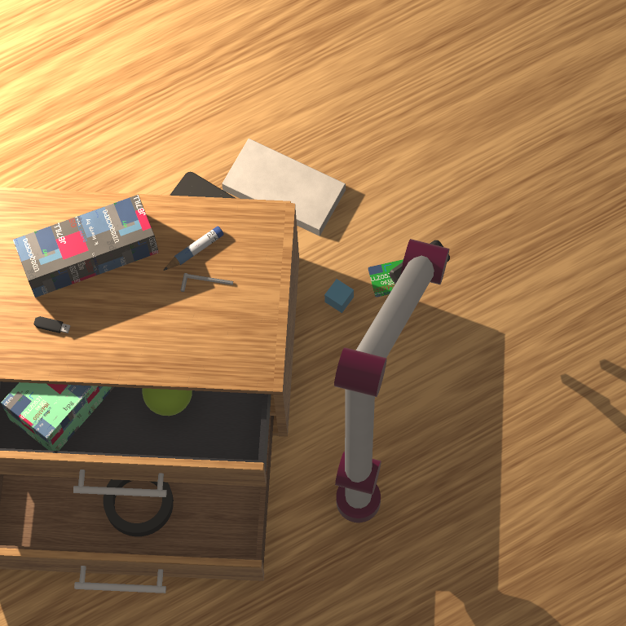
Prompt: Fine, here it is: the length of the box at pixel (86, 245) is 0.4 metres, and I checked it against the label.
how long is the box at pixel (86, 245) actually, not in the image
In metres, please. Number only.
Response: 0.4

